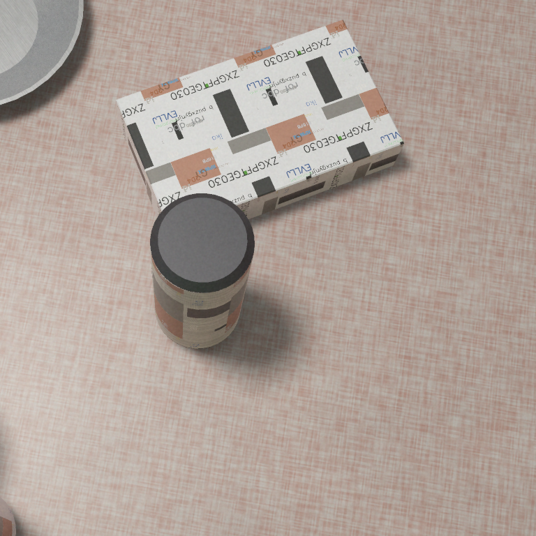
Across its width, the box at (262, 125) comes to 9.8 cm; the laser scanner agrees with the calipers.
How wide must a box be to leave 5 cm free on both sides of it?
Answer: 19.8 cm.
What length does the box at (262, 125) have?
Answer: 15.8 cm.
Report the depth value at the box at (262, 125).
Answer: 65.2 cm.
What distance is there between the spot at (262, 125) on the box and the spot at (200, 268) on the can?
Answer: 16.2 cm.
